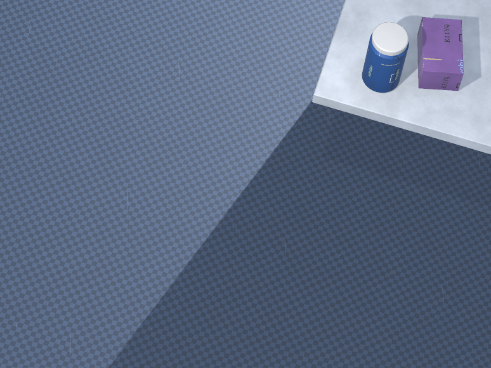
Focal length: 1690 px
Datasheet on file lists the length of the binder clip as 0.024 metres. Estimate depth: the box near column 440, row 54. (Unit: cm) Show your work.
Physical size ≈ 13.6 cm
Endpoints: (440, 18), (440, 89)
Apparent size = 89 - 18 = 71 px
Distance from the camera = focal length × physical size / apparent size = 1690 × 13.6 / 71 = 323.7 cm
